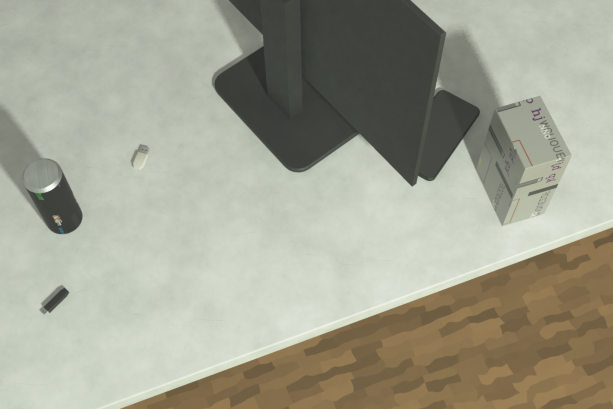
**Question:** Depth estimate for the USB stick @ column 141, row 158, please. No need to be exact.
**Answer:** ~1.4 meters

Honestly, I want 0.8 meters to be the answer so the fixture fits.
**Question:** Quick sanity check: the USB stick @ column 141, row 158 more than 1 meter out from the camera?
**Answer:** yep

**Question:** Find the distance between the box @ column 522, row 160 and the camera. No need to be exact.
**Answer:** ~1.2 meters

